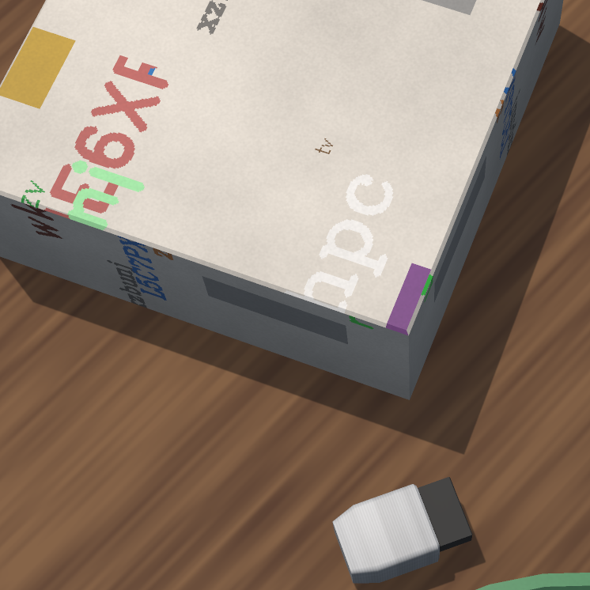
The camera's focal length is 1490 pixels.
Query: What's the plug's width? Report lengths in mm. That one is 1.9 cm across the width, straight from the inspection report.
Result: 19
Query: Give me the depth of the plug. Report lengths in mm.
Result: 346
